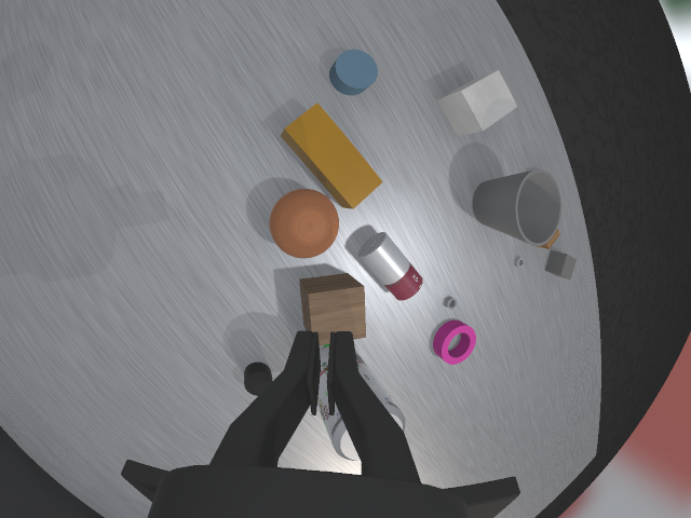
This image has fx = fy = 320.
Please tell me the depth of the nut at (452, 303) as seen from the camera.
350 millimeters

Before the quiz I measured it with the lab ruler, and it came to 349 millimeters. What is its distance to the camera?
349 millimeters

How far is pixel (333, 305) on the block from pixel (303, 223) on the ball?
72 millimeters

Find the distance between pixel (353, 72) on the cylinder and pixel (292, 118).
68 millimeters

